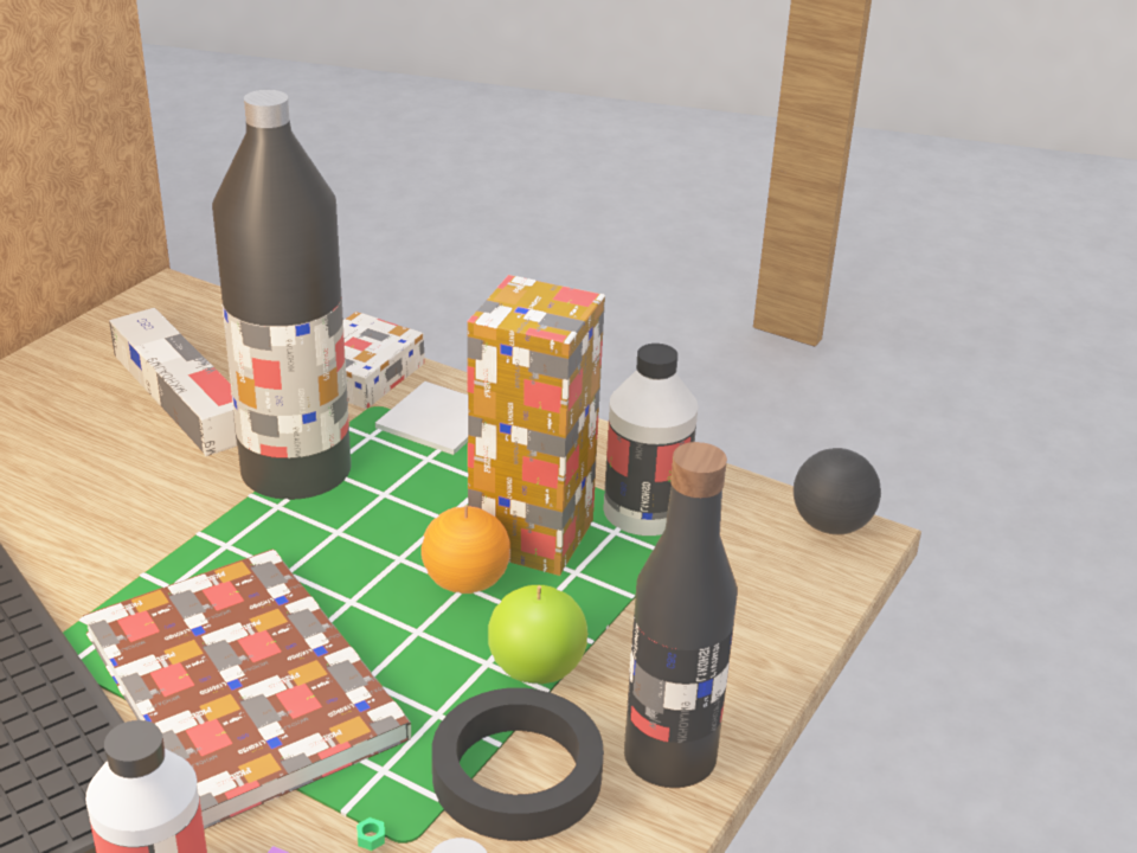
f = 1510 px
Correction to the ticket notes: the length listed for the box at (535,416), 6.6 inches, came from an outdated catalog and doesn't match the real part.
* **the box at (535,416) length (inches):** 8.3
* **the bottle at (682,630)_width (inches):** 2.3
